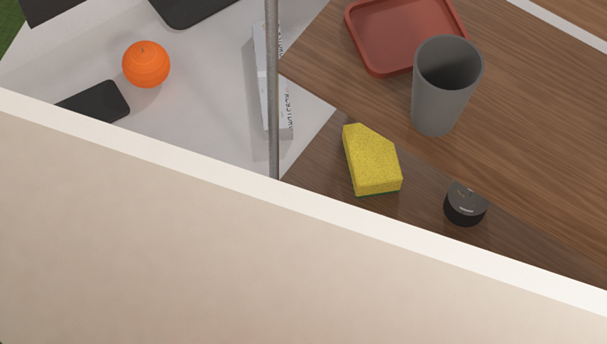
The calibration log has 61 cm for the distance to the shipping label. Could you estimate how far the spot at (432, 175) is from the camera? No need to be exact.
126 cm.
